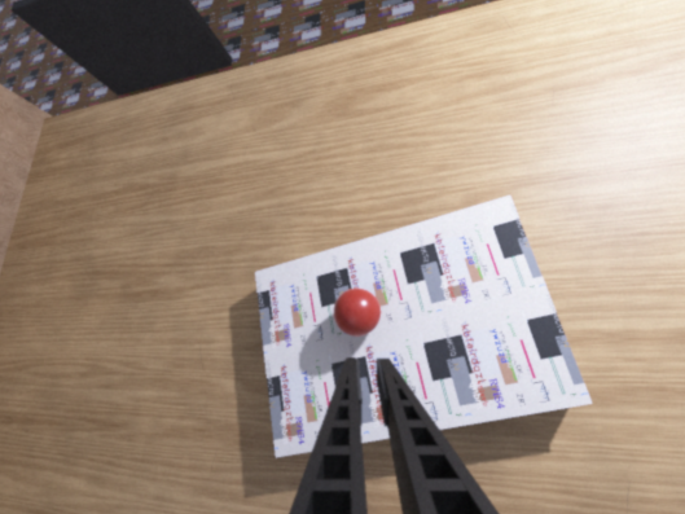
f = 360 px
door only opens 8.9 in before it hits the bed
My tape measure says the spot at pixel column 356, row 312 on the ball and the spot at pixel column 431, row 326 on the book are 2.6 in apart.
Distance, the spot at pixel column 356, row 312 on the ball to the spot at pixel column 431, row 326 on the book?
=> 2.6 in
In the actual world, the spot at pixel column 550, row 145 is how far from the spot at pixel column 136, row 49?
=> 66.2 in
